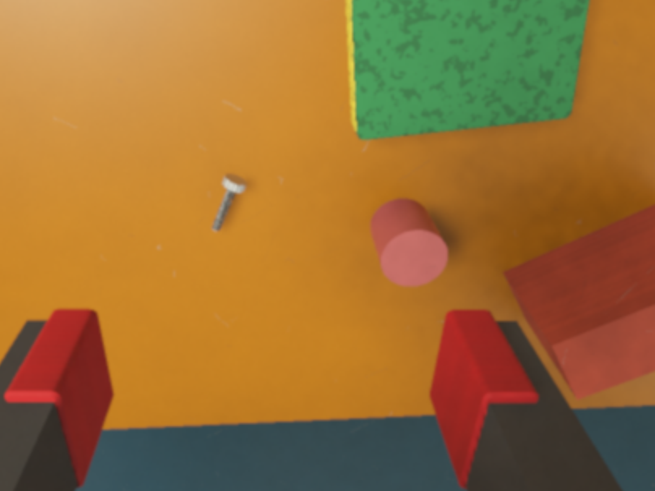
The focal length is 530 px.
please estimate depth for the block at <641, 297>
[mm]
About 259 mm
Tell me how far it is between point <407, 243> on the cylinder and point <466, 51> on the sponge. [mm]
About 89 mm
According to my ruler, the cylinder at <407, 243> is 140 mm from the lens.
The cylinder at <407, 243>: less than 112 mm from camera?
No
